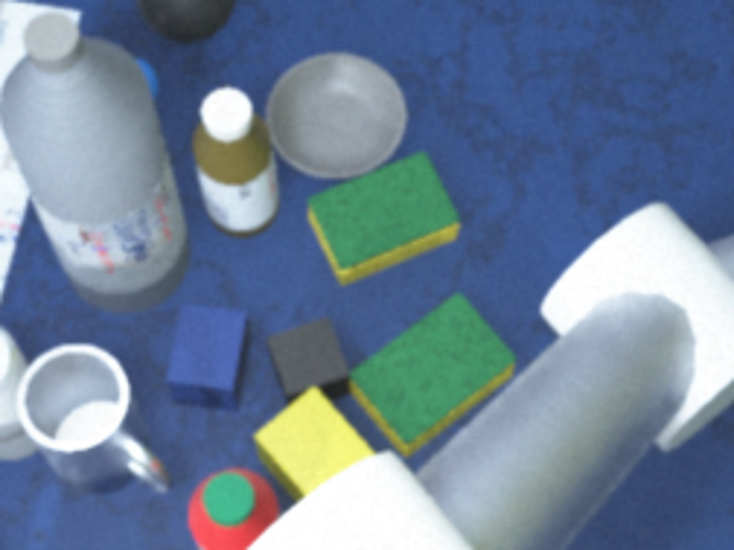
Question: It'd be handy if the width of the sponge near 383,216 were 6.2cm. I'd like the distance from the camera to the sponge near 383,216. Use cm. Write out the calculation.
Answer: Actual span ≈ 6.4 cm
Opposite edges: (366, 176), (401, 259)
Span in the image = √((401 - 366)² + (259 - 176)²) = 90 px
Focal length ≈ 1680 px
Depth = focal length × actual span / span in the image = 1680 × 6.4 / 90 = 119.5 cm
